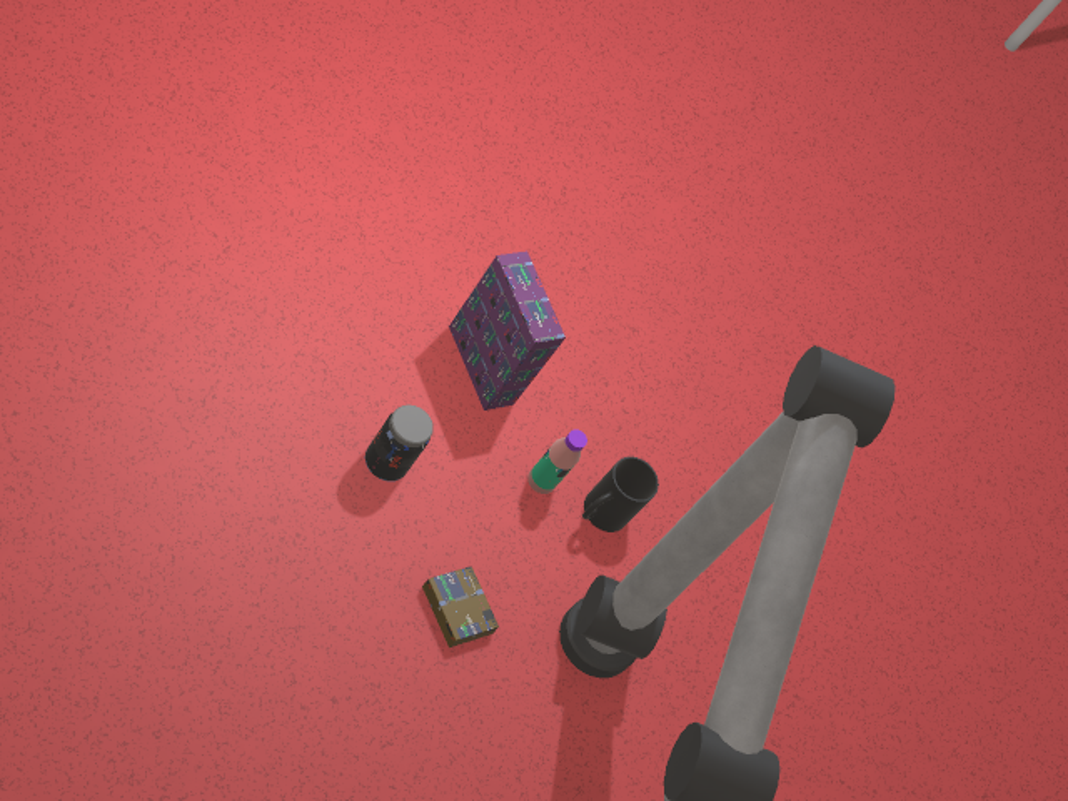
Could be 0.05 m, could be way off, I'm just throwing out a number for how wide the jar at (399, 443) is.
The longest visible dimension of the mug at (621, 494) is 0.13 m.
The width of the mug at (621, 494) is 0.07 m.
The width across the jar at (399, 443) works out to 0.06 m.
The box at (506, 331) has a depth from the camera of 2.74 m.
